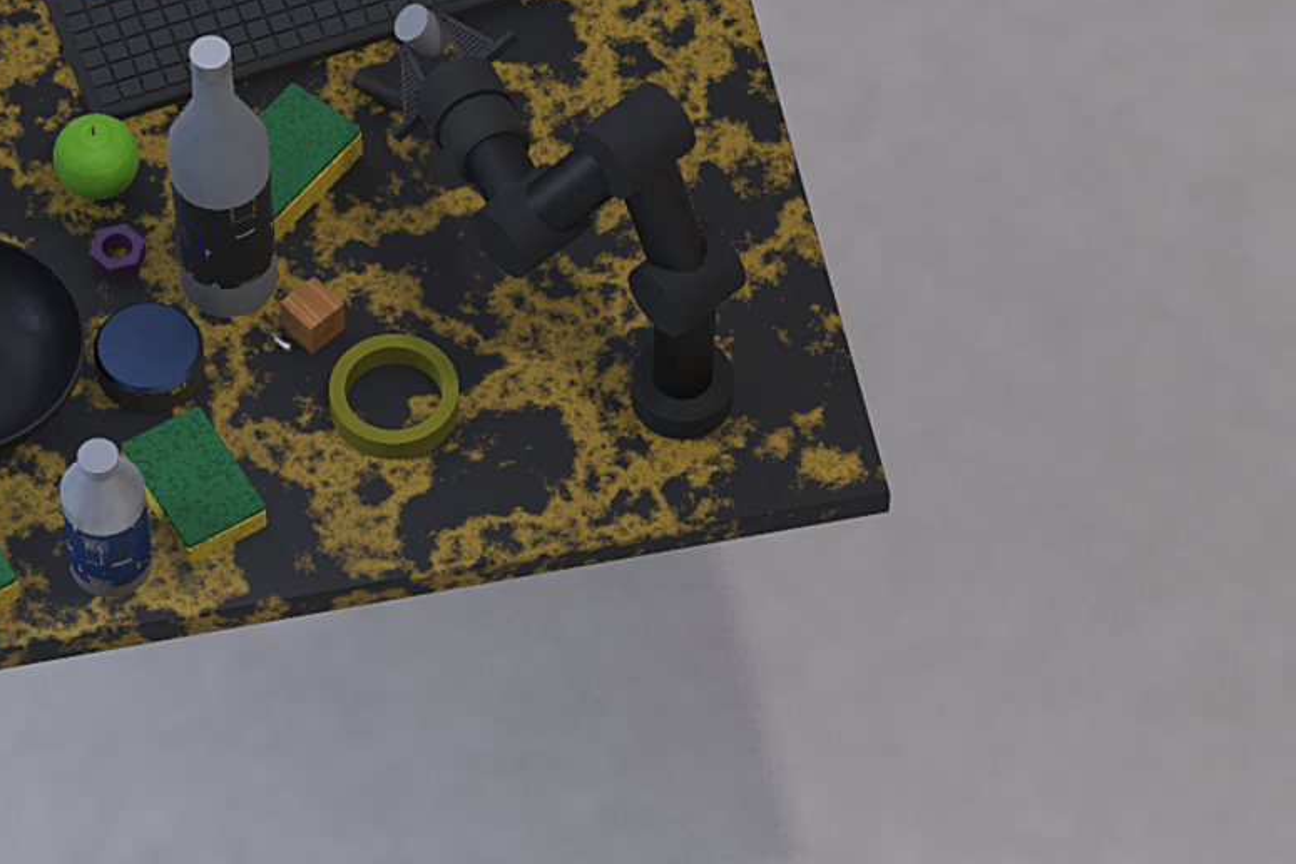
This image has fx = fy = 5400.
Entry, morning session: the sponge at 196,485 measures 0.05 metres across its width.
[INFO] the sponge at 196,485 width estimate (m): 0.05
